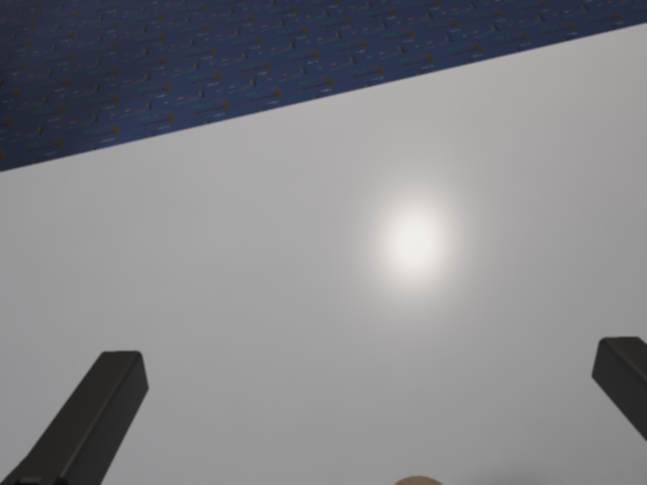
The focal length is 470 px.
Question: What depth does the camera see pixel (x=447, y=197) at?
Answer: 34.8 centimeters

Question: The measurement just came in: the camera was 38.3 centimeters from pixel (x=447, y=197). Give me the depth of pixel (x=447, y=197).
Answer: 38.3 centimeters

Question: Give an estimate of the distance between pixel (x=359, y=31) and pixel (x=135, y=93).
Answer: 120 centimeters

